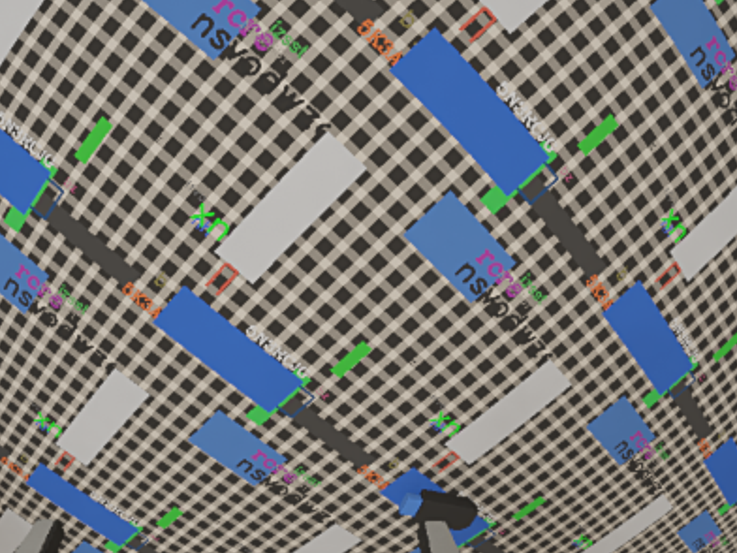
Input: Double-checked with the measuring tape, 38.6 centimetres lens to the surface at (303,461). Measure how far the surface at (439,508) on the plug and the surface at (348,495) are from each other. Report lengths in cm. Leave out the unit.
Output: 7
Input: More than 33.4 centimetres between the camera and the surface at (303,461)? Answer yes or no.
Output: yes
